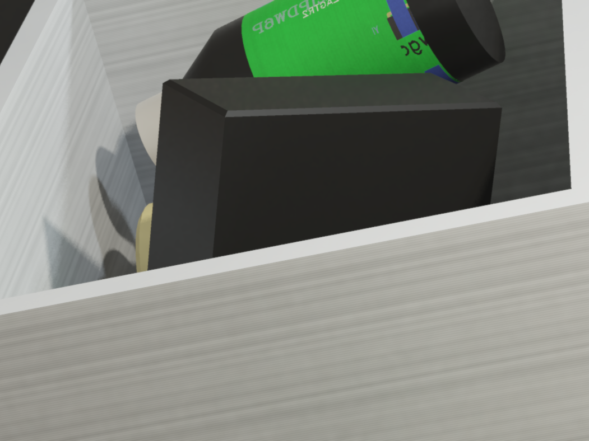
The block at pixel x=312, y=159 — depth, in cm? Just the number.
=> 68.8
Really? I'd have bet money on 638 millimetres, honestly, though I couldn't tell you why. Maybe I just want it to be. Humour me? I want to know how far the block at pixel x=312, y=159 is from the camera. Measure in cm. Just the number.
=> 68.8
